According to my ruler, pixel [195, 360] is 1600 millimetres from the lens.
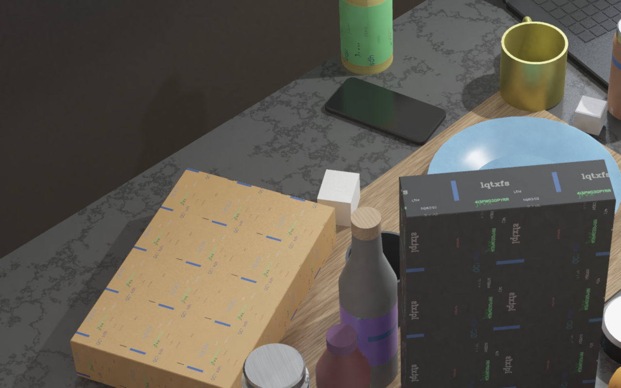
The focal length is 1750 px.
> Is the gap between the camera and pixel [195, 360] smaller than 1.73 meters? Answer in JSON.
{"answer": true}
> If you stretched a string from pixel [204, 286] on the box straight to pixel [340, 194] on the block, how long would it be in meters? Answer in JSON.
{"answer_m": 0.19}
